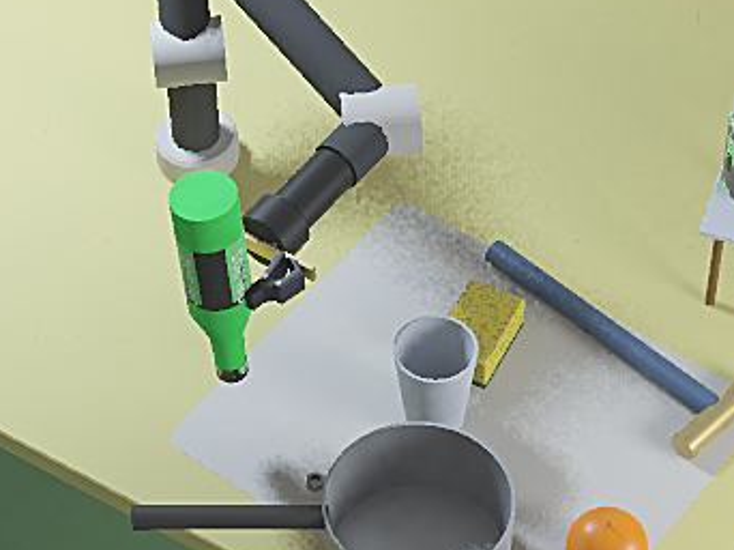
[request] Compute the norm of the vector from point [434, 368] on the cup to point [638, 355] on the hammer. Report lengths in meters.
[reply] Approx. 0.19 m.
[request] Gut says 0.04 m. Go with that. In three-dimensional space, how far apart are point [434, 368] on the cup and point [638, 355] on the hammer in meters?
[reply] Approx. 0.19 m.
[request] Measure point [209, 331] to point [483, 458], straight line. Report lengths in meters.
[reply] Approx. 0.27 m.
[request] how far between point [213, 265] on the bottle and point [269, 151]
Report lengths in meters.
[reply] Approx. 0.45 m.
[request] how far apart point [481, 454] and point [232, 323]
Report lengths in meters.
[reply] Approx. 0.25 m.
